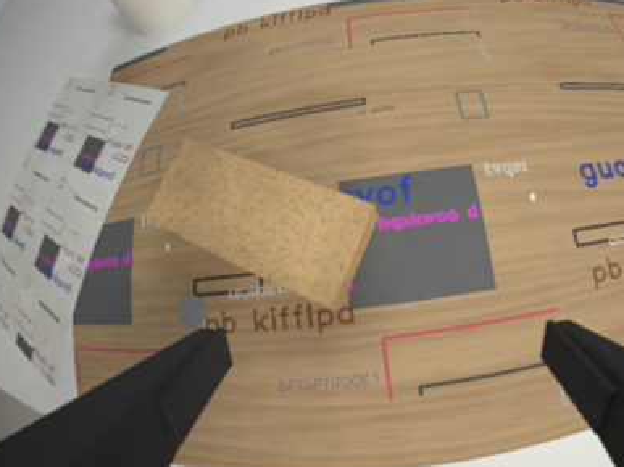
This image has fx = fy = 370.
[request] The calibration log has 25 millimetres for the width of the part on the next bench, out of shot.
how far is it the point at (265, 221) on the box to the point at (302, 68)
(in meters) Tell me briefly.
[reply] About 0.142 m.
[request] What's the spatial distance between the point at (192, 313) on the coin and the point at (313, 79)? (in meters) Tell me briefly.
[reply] Close to 0.197 m.
